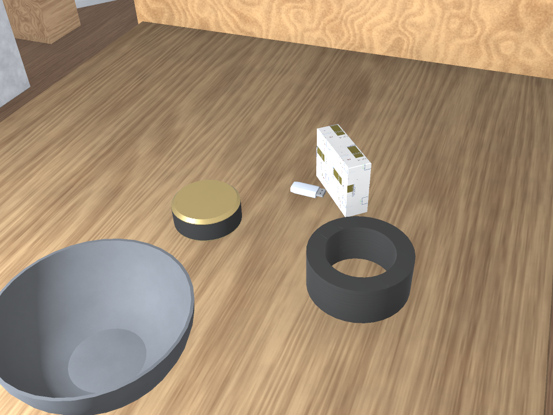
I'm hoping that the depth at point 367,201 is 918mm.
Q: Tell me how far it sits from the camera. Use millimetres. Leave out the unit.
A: 740
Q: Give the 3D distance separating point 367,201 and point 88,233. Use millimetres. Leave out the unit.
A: 348
